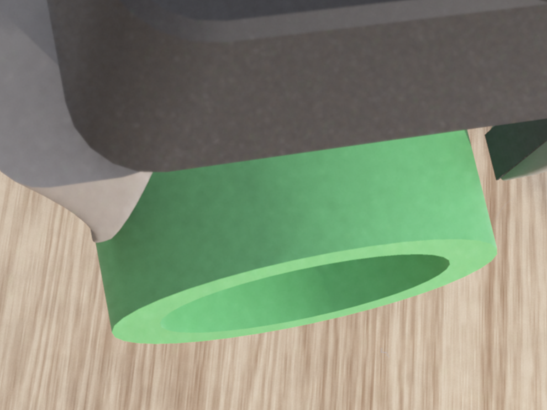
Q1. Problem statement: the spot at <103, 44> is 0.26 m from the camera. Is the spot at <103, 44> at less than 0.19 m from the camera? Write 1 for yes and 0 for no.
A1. 0

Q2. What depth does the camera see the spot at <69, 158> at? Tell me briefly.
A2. 0.32 m from the camera.

